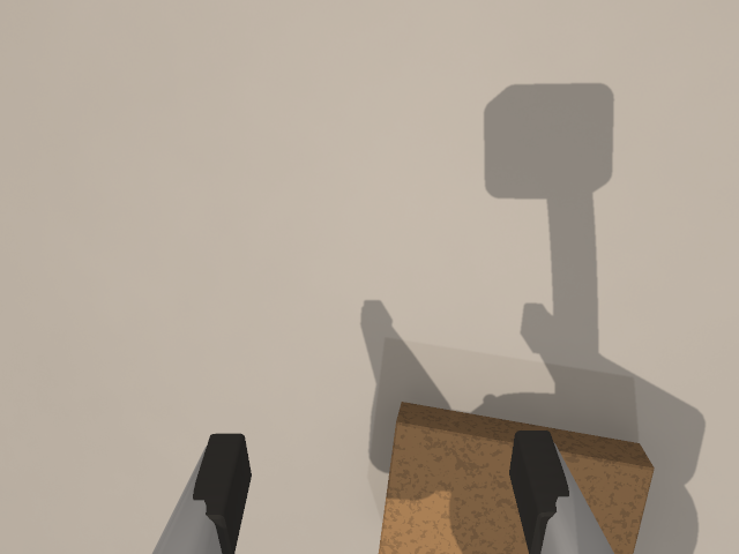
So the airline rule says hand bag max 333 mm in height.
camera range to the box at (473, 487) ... 225 mm
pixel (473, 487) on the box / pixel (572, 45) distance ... 166 mm
